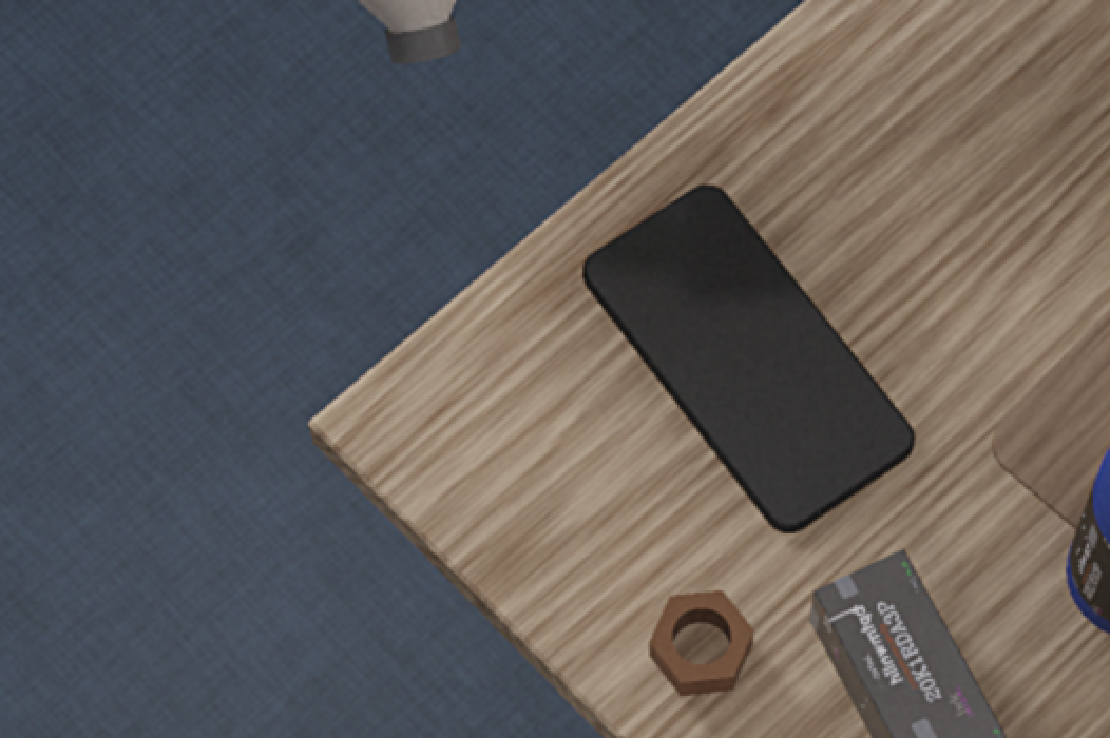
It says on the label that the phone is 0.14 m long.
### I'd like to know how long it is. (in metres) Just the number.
0.14

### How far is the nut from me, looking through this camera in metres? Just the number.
1.18

